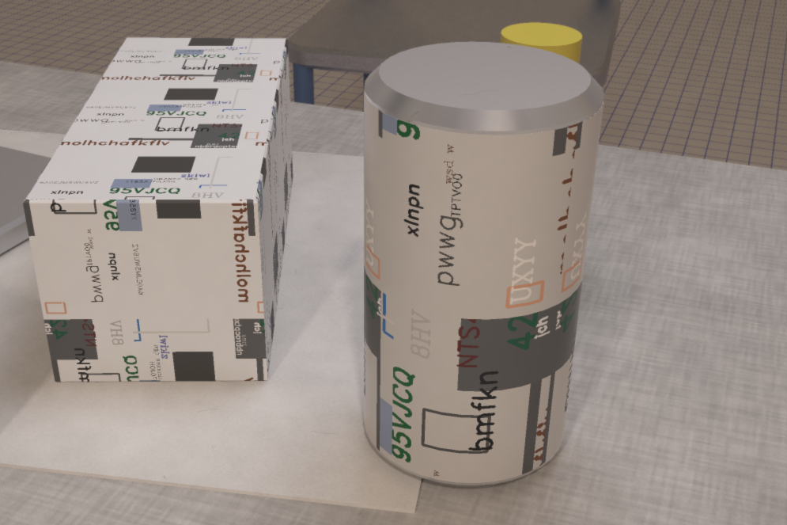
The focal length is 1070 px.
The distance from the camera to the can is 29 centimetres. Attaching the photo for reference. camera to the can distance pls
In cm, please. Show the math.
Distance from the camera ≈ 29.0 cm (your figure)
Answer: 29.0 cm
